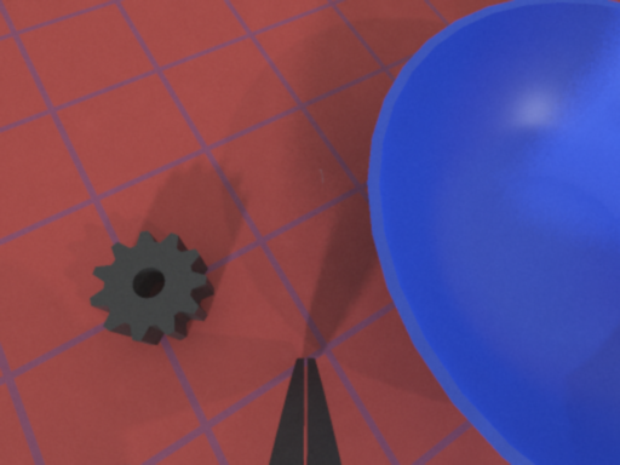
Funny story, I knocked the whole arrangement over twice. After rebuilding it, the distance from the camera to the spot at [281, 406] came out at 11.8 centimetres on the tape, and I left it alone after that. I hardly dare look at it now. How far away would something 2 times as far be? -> 23.6 centimetres
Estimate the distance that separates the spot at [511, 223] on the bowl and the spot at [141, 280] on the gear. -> 12.9 centimetres
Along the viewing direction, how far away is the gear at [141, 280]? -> 11.6 centimetres
